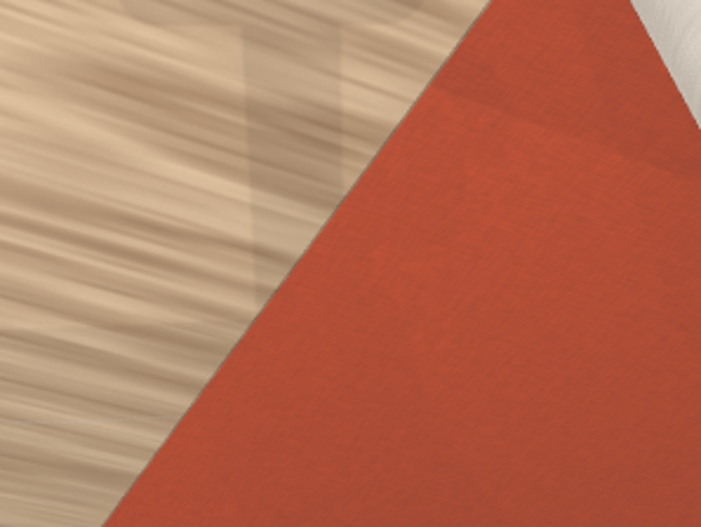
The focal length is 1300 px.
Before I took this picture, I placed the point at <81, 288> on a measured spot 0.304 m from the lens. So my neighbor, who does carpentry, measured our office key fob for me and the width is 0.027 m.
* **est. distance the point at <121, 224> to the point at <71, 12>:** 0.06 m.
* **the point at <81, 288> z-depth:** 0.304 m.
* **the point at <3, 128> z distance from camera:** 0.265 m.
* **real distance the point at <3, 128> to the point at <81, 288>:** 0.052 m.
